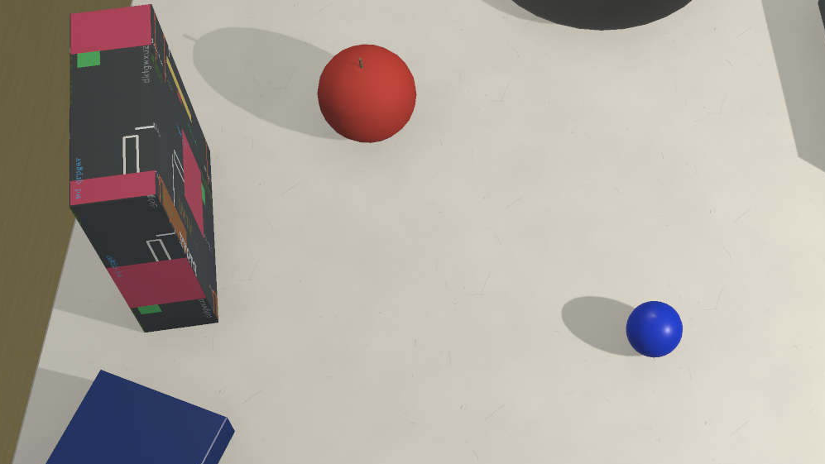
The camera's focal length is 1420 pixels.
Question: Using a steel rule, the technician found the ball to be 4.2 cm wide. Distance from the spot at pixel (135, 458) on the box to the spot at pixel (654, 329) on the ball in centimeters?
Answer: 38.9 cm

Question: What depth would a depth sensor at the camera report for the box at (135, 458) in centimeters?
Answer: 102 cm

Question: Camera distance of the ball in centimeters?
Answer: 105.3 cm

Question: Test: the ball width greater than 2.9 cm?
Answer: yes

